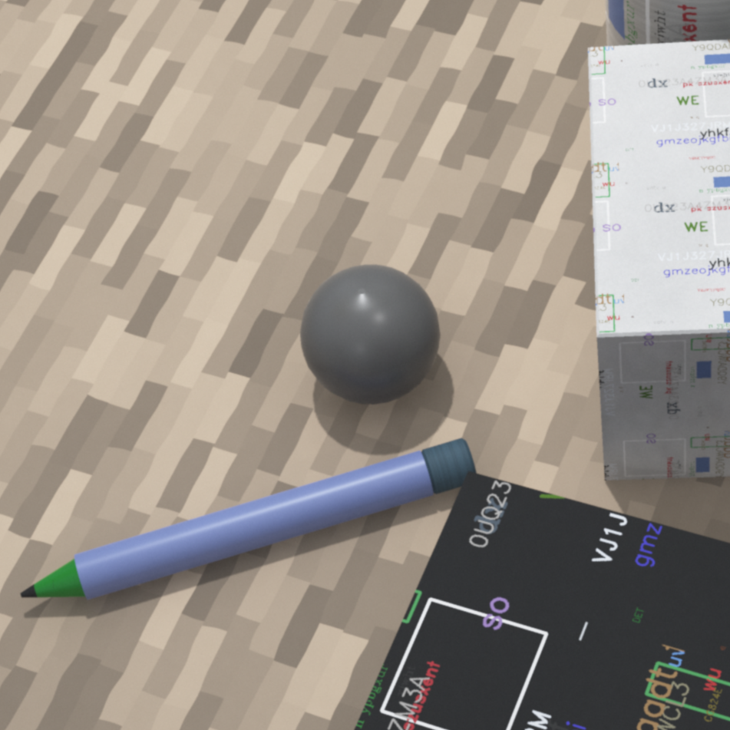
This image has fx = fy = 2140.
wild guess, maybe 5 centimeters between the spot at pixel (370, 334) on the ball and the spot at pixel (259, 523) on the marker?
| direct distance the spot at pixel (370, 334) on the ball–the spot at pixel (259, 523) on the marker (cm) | 7 |
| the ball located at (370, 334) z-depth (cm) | 67 |
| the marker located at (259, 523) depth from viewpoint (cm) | 67 |
